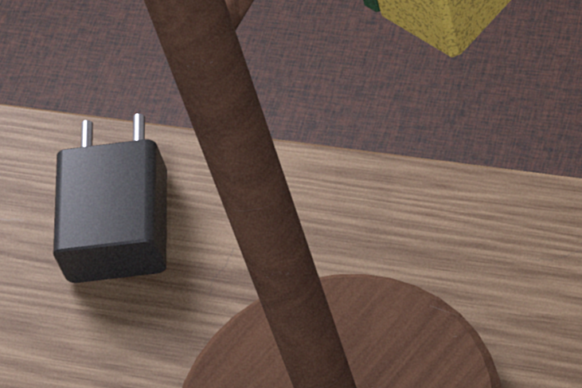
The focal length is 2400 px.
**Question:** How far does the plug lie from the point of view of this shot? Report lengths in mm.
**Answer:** 822 millimetres.

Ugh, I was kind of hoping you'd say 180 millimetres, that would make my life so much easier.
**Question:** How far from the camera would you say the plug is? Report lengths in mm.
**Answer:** 822 millimetres.

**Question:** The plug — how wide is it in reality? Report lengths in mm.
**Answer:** 39 millimetres.

